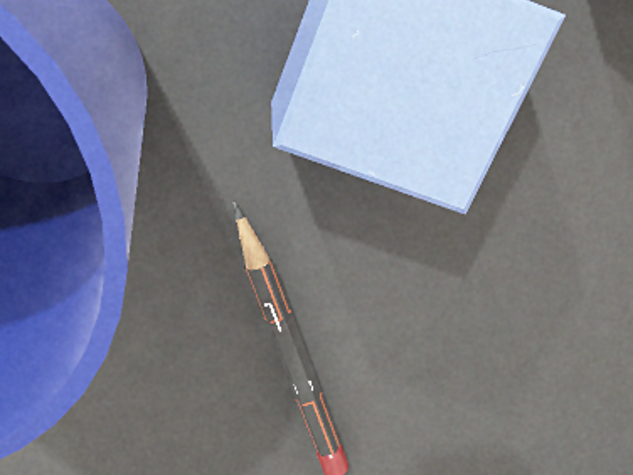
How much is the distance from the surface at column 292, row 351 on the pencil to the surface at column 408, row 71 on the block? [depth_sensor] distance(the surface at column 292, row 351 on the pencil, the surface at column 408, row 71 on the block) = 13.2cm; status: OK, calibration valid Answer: It comes to 13.2cm.
